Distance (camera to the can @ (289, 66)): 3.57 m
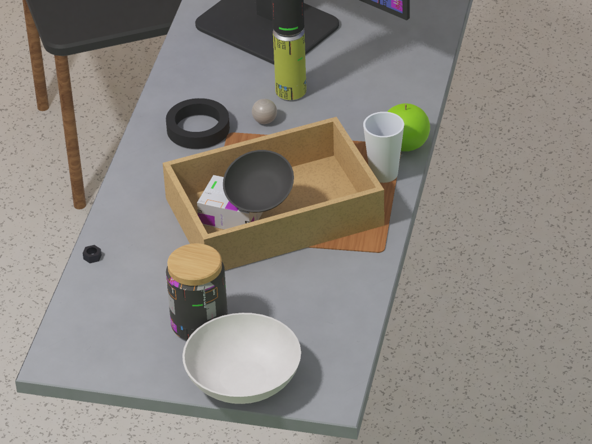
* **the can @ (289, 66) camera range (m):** 3.57
